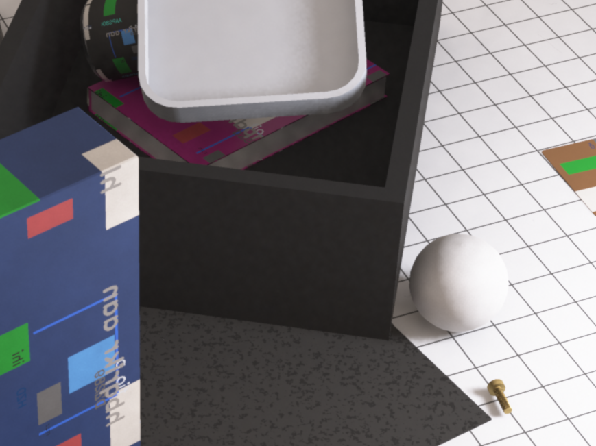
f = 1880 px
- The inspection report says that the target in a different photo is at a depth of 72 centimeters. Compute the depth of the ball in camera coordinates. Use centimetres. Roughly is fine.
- Approx. 124 centimeters
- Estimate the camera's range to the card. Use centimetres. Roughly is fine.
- Approx. 142 centimeters
